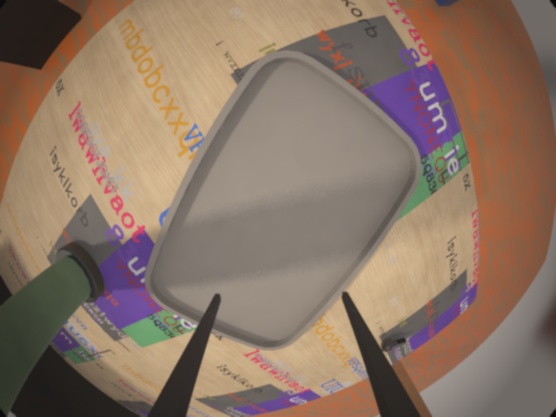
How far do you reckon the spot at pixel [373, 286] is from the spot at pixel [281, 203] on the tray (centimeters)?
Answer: 16
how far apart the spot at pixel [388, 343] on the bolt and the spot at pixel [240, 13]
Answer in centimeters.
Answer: 47.1
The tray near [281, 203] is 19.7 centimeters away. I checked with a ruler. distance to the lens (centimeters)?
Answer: 19.7
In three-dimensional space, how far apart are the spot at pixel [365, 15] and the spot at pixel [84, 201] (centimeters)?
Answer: 38.6
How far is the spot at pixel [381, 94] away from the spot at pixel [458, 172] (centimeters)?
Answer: 15.1
